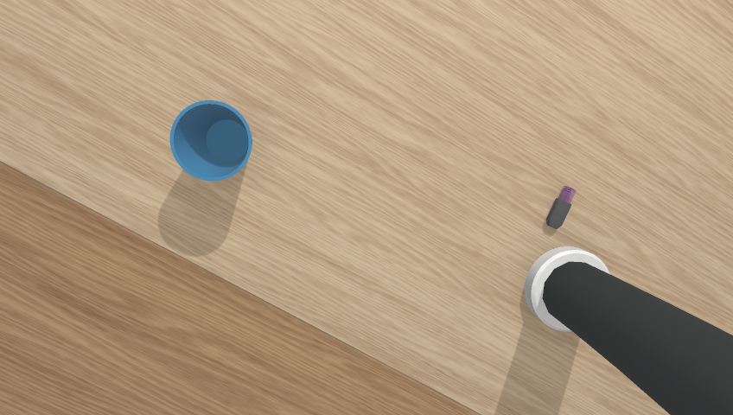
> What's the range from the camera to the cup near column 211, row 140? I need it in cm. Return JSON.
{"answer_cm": 49.2}
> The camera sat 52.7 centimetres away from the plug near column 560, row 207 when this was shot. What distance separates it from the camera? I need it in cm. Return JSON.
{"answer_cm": 52.7}
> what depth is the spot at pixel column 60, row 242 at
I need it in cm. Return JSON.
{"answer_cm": 138.7}
